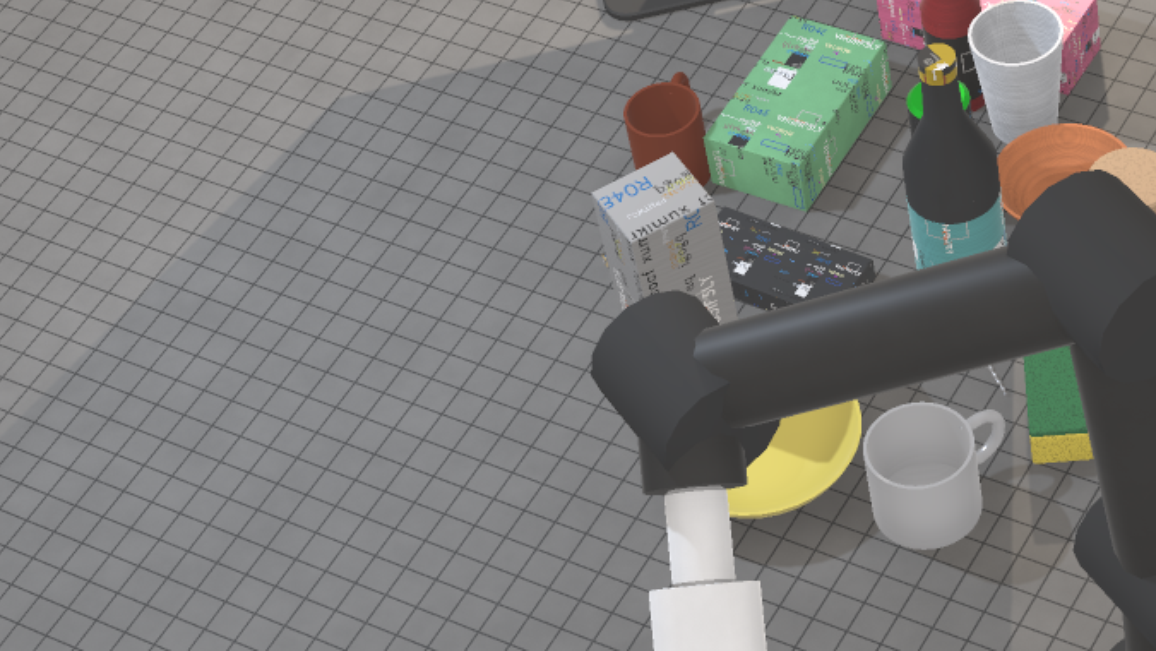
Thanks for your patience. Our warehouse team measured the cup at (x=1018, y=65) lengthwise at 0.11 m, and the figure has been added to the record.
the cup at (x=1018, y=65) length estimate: 0.11 m
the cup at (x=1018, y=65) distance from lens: 2.82 m
